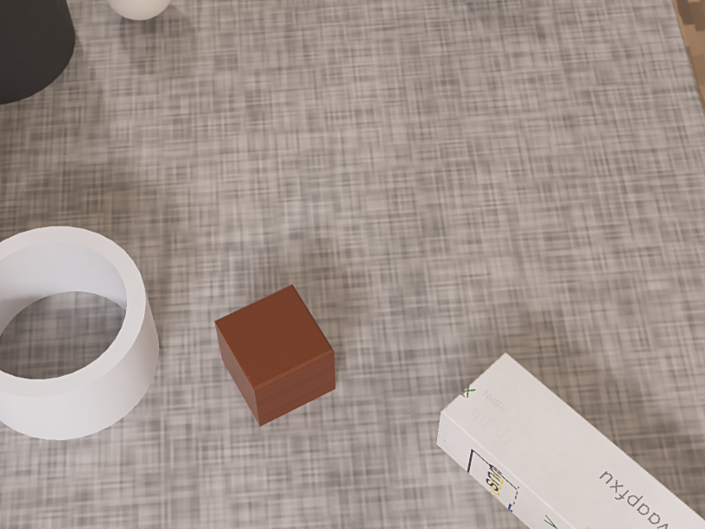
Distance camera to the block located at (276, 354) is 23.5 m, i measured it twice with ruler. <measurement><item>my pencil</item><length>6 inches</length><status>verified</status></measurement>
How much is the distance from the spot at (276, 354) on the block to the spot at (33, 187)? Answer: roughly 7.6 inches
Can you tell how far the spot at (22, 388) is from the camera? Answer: Roughly 22.9 inches from the viewpoint.
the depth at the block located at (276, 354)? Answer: Roughly 23.5 inches. The 23.5 m figure must have the wrong number or unit.
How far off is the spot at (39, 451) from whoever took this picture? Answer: Approximately 24.3 inches.
